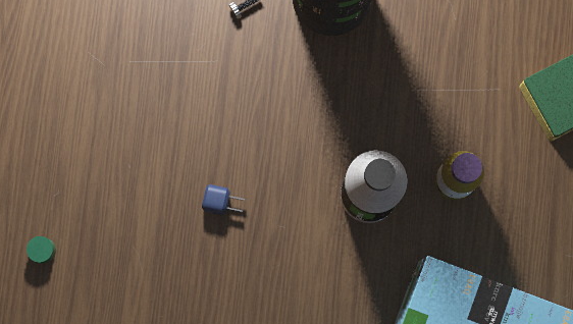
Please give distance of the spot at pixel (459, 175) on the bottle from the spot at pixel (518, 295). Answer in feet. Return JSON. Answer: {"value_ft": 0.4}
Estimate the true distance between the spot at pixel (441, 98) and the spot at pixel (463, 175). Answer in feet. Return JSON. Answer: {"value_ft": 0.4}
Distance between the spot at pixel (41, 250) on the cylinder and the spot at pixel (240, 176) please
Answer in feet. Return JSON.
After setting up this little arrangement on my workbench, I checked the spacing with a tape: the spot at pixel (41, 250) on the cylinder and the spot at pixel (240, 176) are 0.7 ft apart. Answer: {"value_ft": 0.7}
